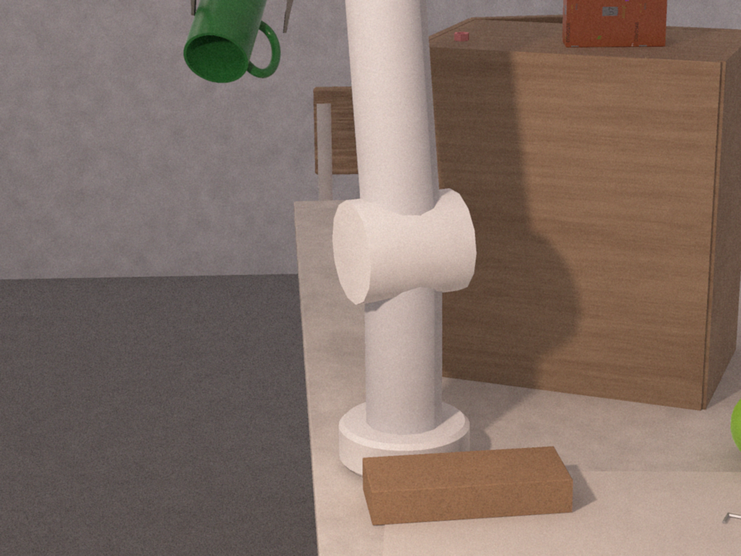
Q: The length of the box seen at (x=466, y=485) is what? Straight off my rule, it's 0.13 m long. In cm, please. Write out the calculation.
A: Physical span ≈ 13.0 cm (from the question)
There's nothing to calculate: the length is 13.0 cm.
